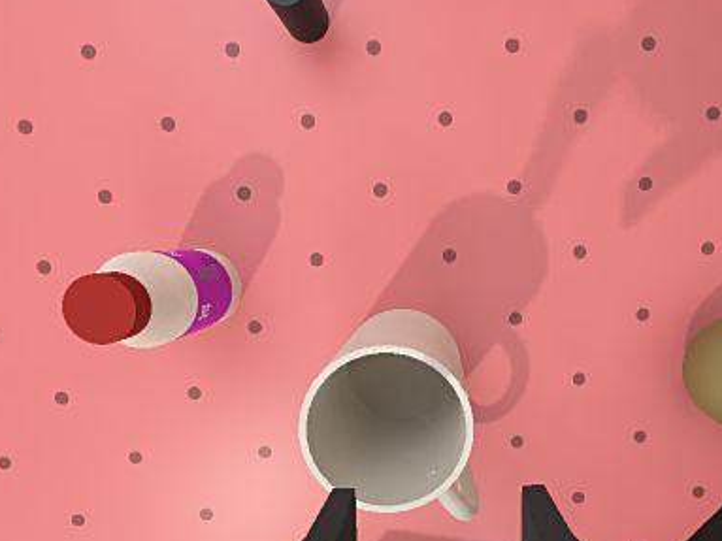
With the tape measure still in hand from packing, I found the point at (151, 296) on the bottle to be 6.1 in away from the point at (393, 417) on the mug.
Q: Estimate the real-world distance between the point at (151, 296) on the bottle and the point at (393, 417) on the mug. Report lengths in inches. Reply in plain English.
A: Straight-line distance, the point at (151, 296) on the bottle to the point at (393, 417) on the mug: 6.1 in.
